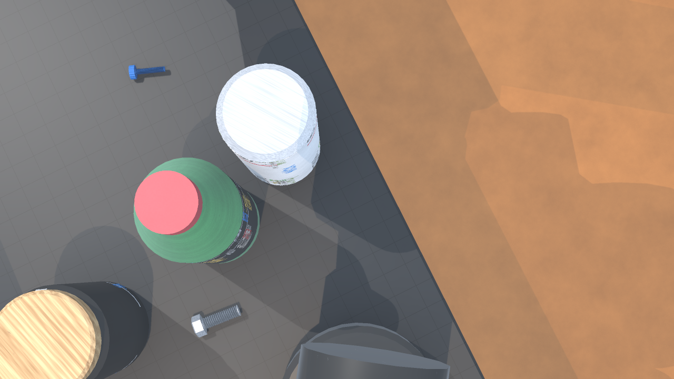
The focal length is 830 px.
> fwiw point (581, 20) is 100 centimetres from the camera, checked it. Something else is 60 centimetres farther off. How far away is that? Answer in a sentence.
Going by the figure you gave, it's 160 centimetres.
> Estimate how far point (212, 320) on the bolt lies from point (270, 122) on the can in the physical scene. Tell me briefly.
Straight line: 13.2 centimetres.
